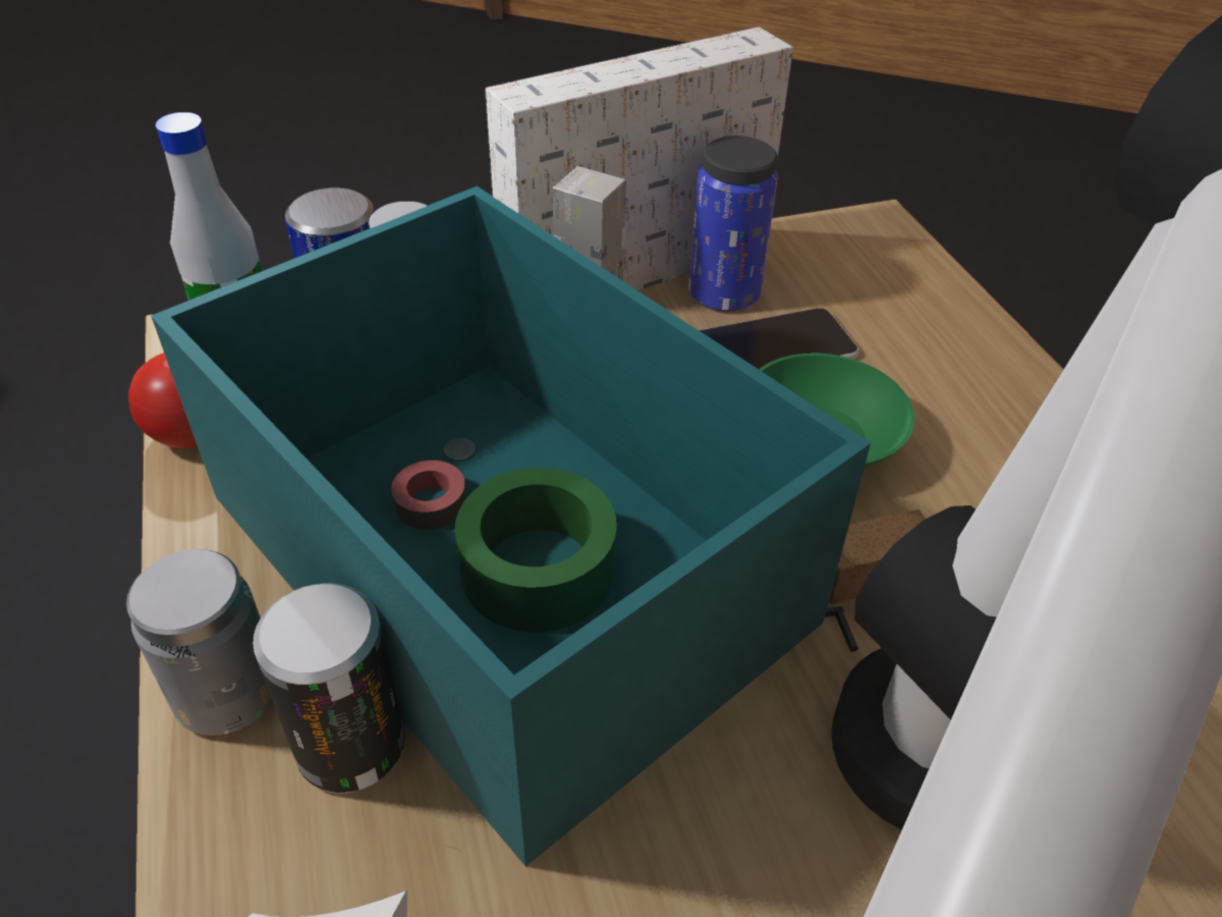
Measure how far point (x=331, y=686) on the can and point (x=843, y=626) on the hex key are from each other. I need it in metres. 0.346 meters
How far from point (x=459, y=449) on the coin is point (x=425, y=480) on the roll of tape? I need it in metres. 0.047 meters
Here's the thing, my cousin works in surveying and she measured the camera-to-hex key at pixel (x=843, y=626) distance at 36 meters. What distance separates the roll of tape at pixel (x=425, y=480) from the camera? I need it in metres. 0.782 meters
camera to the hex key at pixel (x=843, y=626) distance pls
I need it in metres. 36 meters can't be right. It looks like about 0.698 meters.
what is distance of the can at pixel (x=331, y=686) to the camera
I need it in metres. 0.533 meters
